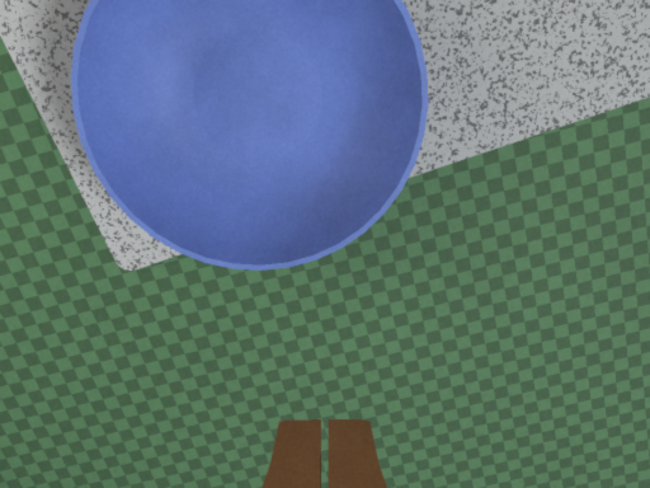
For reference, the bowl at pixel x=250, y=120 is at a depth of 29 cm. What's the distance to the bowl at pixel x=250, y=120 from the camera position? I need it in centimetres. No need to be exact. 29 cm, as you mentioned.
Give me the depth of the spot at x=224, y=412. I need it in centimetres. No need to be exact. The depth is 36 cm.
